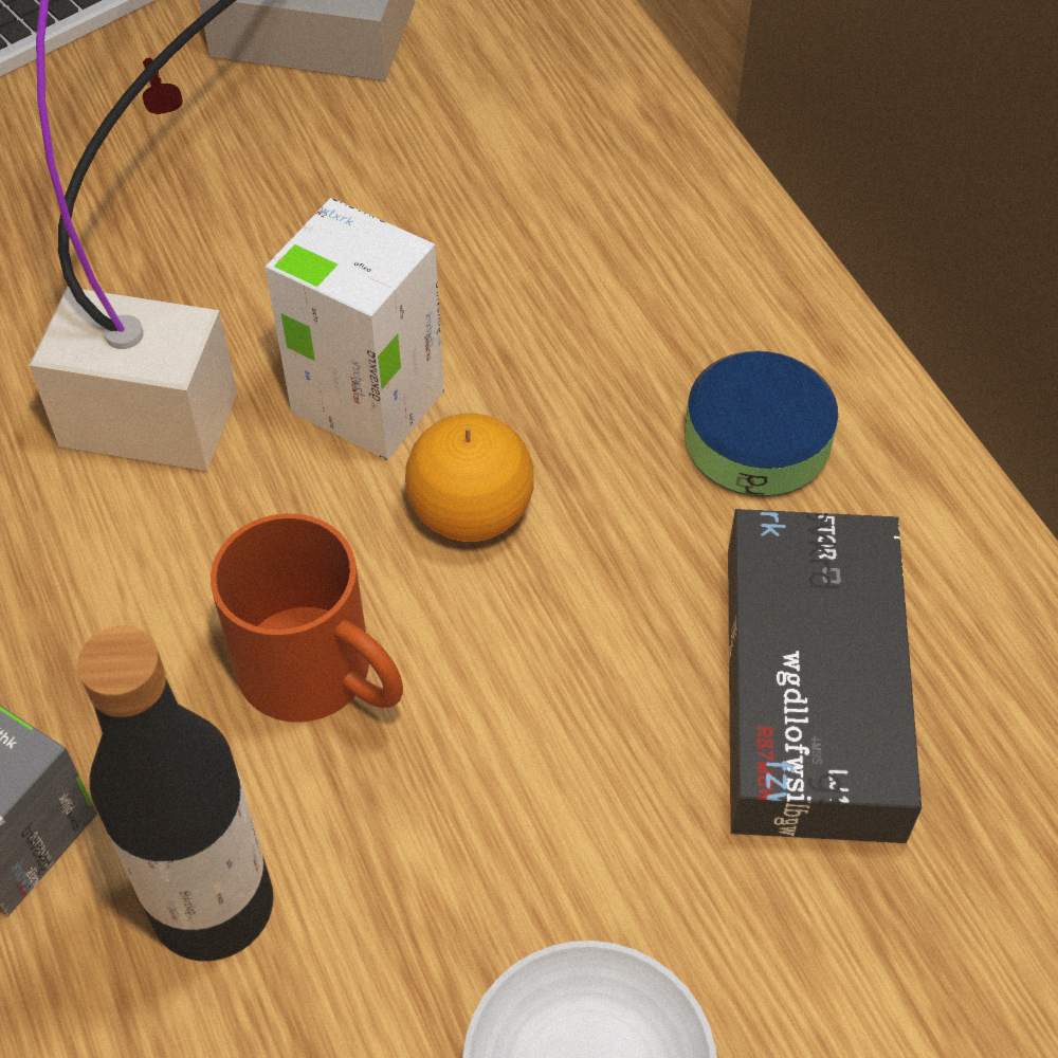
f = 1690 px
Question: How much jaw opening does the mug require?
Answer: About 6.9 cm across.

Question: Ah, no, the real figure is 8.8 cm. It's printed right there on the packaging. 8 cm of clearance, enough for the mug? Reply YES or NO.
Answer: NO.

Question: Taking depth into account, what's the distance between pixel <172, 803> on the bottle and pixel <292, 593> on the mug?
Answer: Straight line: 29.7 cm.

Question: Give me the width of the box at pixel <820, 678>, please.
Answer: 11.5 cm wide.

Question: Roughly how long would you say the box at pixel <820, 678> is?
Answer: 22.3 cm.

